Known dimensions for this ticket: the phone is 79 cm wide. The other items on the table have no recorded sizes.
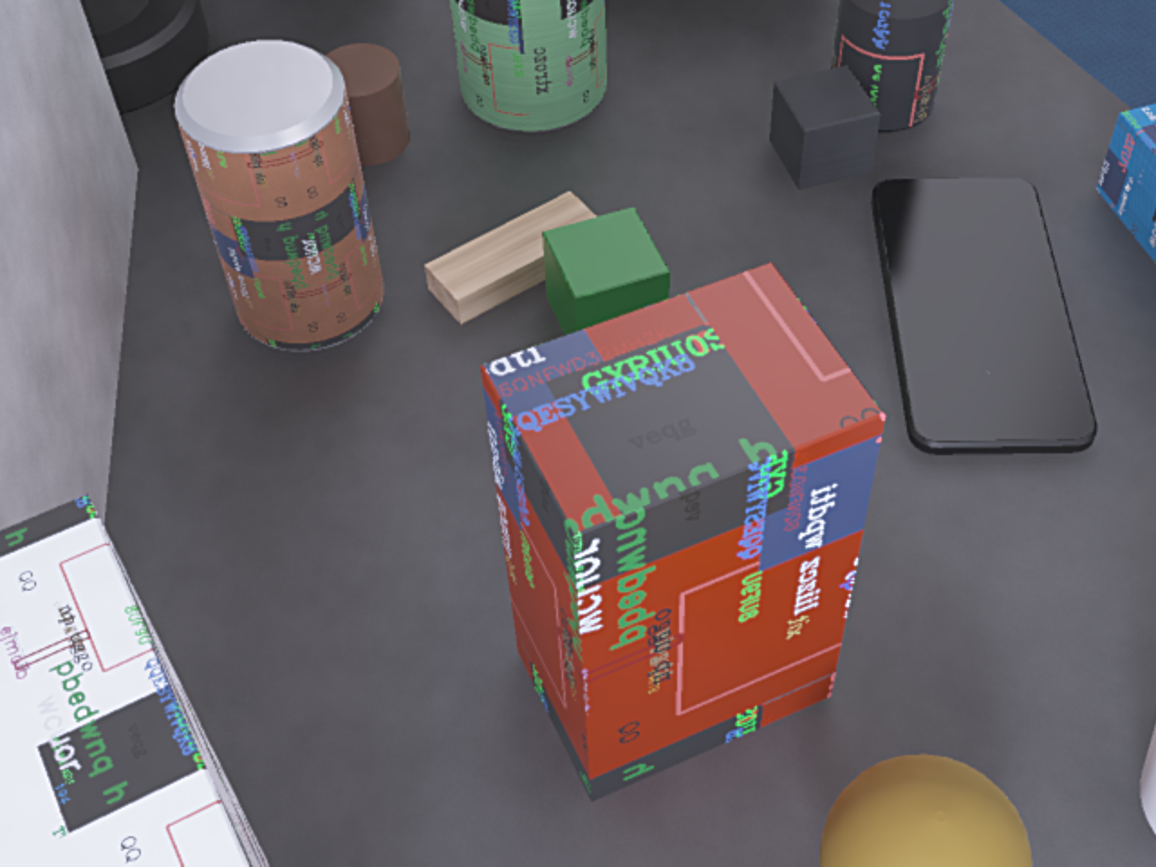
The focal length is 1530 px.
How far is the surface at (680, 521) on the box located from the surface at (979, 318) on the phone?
289 mm
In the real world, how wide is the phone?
About 79 mm, going by the photo. Is 79 cm a typo?
